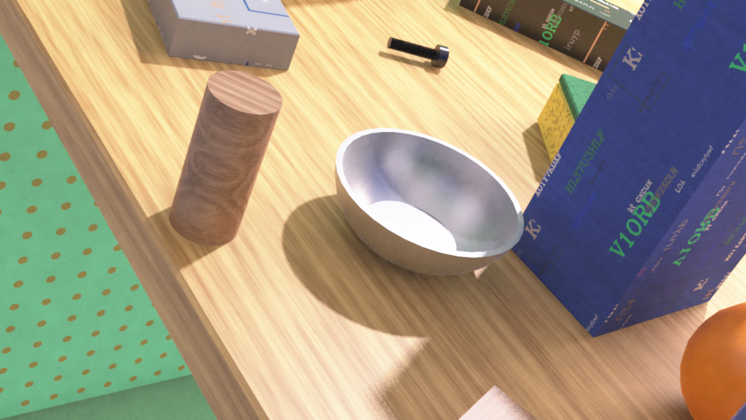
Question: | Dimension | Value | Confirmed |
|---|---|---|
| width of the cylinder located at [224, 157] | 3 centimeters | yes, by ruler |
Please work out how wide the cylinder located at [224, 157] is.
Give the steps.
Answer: Real size = 3.0 cm (as stated)
No estimate is needed, so the answer is 3.0 cm.
